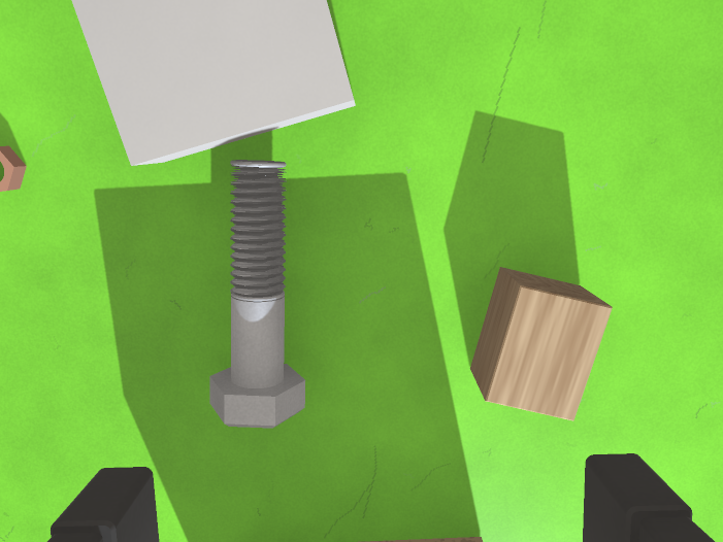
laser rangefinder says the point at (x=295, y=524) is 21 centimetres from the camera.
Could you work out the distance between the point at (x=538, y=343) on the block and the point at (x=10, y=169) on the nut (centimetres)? The straight-line distance between the point at (x=538, y=343) on the block and the point at (x=10, y=169) on the nut is 16.4 centimetres.
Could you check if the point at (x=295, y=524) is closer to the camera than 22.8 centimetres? Yes
